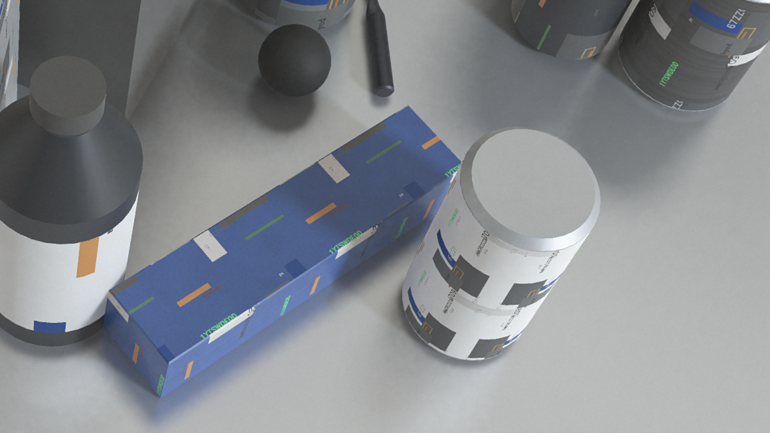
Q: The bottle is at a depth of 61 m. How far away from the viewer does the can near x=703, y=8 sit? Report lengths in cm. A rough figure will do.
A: Approximately 80 cm
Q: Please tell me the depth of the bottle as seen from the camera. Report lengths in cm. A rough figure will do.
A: 61 m can't be right. It looks like about 61 cm.
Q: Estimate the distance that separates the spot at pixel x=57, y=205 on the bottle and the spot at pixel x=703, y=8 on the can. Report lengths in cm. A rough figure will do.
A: Approximately 38 cm
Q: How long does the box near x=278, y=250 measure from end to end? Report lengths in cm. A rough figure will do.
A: Approximately 20 cm
